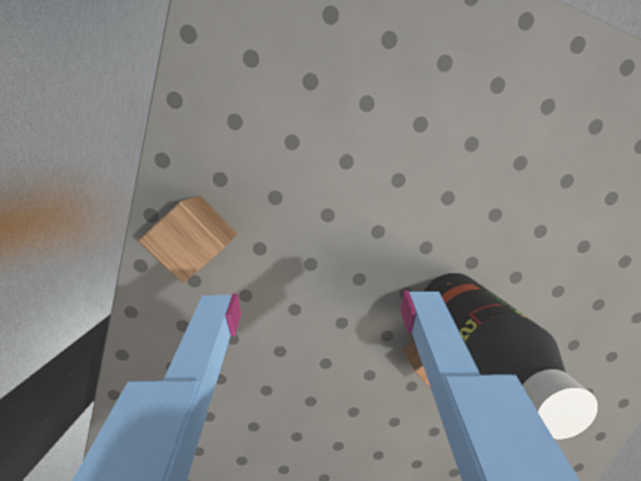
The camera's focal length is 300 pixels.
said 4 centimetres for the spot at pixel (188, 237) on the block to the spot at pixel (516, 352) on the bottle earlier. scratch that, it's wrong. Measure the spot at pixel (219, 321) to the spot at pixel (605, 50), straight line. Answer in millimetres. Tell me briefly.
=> Estimated: 314 millimeters.
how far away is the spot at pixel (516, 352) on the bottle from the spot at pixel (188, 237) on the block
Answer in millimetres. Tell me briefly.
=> About 206 millimeters, straight-line.
